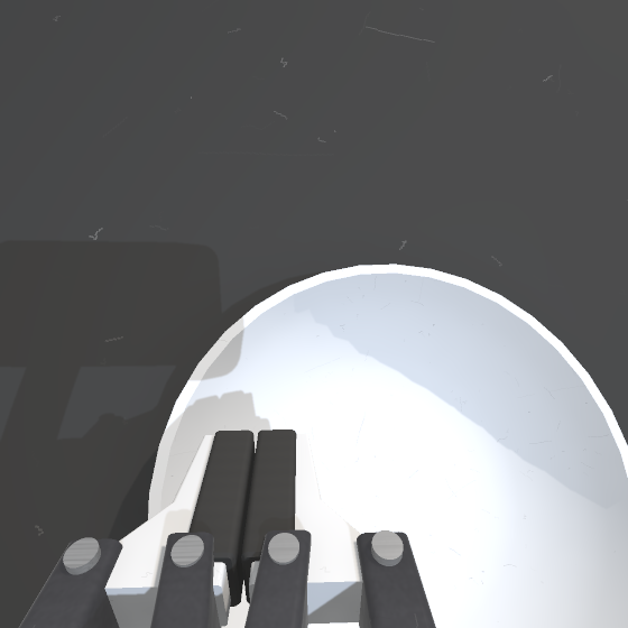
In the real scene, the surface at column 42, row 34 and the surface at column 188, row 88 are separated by 7 cm, point to point.
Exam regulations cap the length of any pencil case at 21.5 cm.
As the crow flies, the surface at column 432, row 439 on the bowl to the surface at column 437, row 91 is 15.5 cm.
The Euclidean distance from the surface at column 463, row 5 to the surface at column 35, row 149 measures 21.4 cm.
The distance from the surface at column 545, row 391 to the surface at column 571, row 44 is 18.8 cm.
